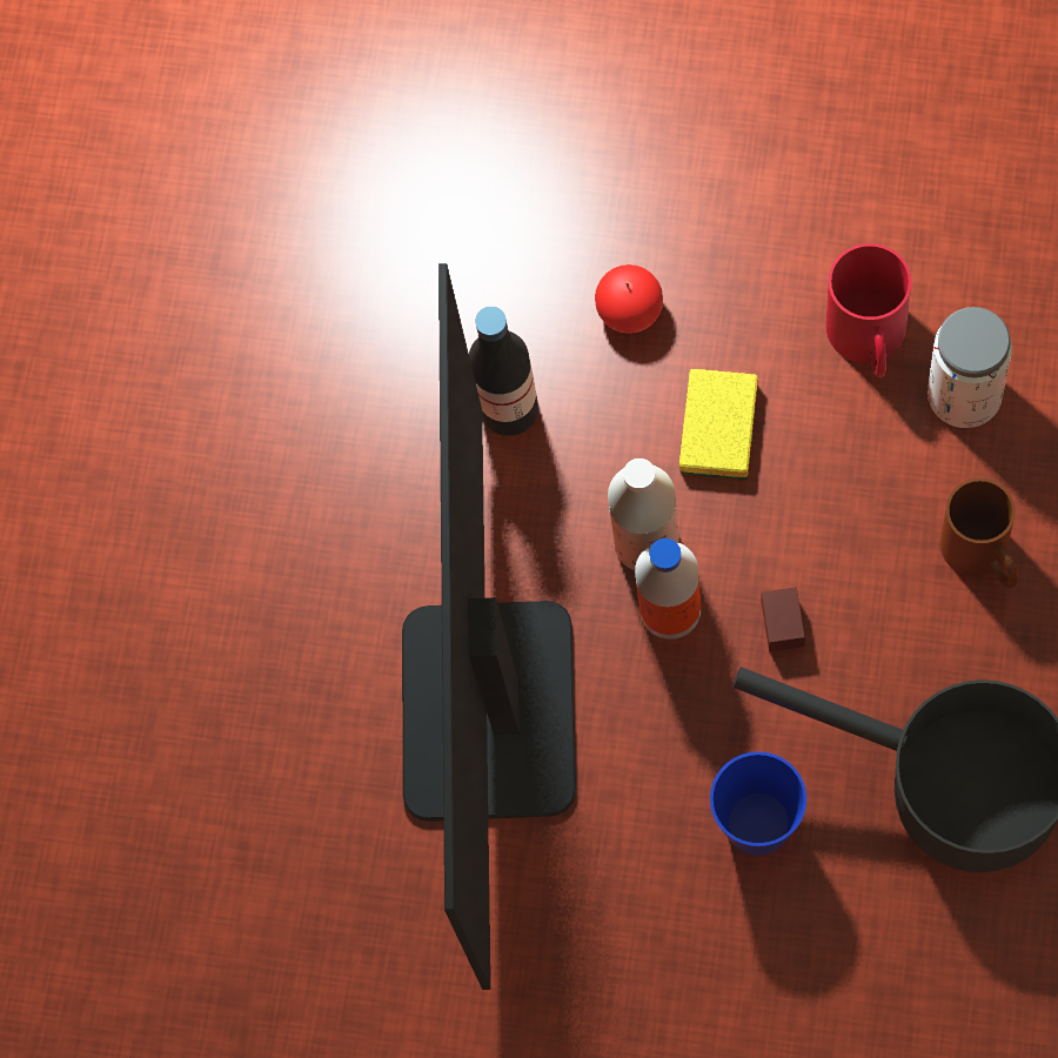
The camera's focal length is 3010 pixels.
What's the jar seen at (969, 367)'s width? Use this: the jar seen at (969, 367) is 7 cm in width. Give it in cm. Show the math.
Physical size = 7.0 cm, as given
So the width is 7.0 cm.
